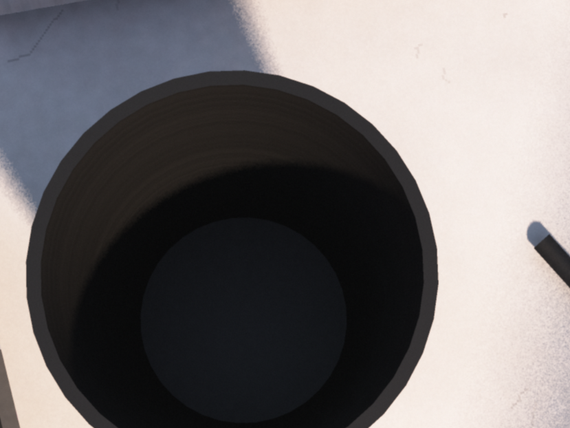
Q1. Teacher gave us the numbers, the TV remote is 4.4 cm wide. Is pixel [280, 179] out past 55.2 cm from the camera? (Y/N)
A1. N

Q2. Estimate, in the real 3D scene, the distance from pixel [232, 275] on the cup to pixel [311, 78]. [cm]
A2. 5.6 cm

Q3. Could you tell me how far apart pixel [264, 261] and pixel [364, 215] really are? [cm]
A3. 6.6 cm

